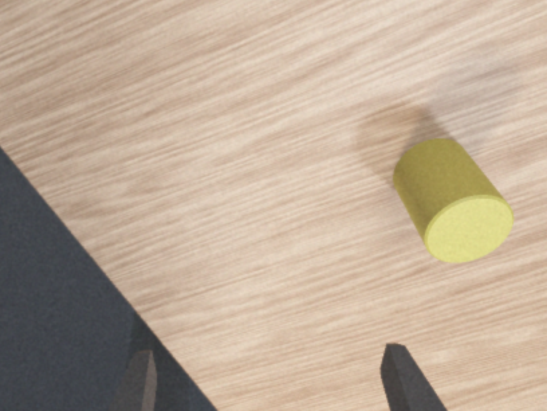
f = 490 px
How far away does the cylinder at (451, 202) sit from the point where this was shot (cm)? I'd say 21.3 centimetres.
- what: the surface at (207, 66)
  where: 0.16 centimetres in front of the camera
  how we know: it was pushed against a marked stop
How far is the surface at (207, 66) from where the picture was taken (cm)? Roughly 21.6 centimetres. The 0.16 centimetres figure must have the wrong number or unit.
